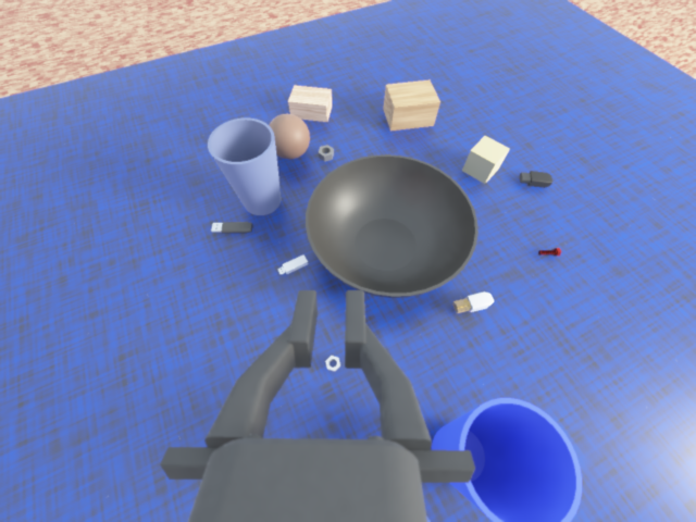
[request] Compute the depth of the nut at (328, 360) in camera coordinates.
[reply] The nut at (328, 360) is at a depth of 32 cm.
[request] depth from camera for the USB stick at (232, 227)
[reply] The distance between the lens and the USB stick at (232, 227) is 39.4 cm.
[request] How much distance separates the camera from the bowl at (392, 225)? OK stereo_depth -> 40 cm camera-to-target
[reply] Relative to the camera, the bowl at (392, 225) sits at a depth of 40 cm.
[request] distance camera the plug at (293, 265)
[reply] The range from the camera to the plug at (293, 265) is 37 cm.
